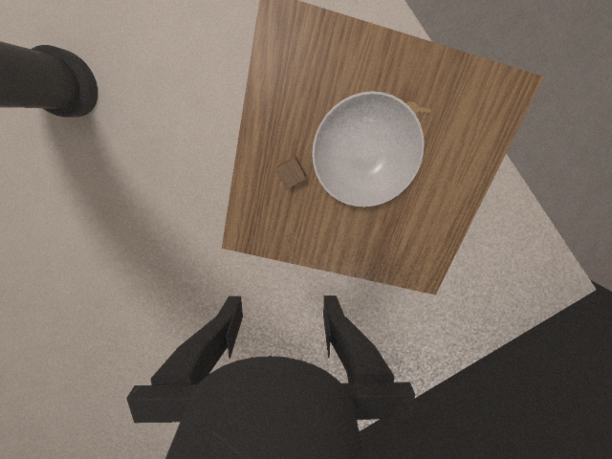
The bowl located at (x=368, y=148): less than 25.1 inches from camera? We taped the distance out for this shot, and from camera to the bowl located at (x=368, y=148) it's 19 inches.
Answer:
Yes
